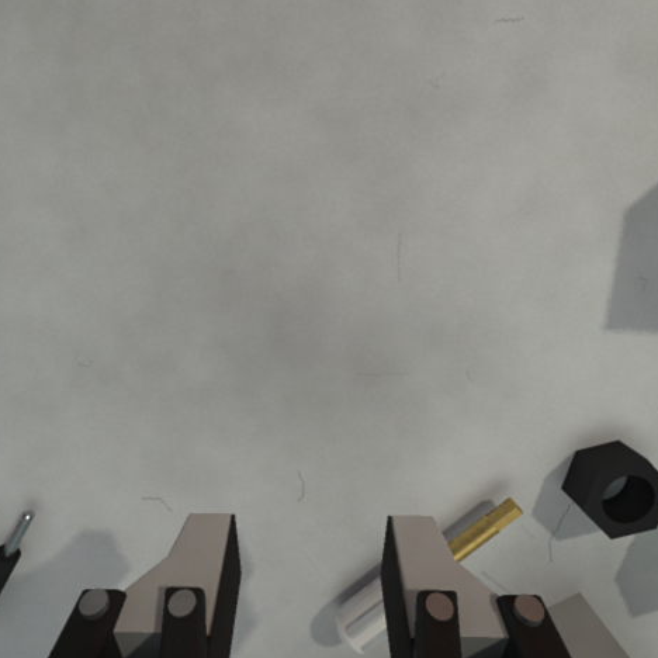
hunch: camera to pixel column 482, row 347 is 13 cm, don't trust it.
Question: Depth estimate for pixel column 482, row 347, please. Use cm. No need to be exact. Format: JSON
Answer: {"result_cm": 16}

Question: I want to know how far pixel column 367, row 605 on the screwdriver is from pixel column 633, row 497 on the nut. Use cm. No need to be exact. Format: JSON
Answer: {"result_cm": 10}

